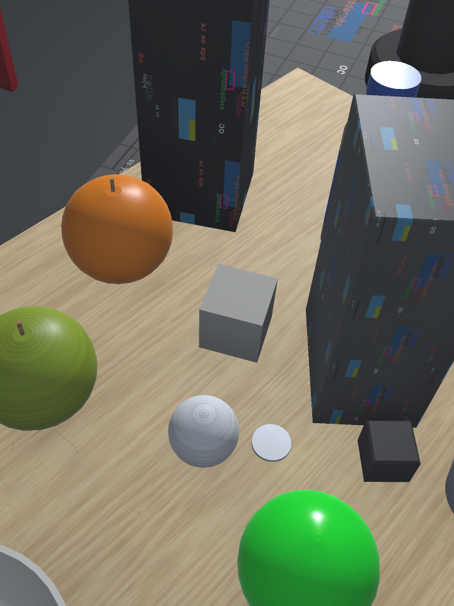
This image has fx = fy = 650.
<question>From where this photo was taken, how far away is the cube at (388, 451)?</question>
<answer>353 mm</answer>
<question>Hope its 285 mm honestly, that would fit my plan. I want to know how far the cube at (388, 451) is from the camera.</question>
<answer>353 mm</answer>
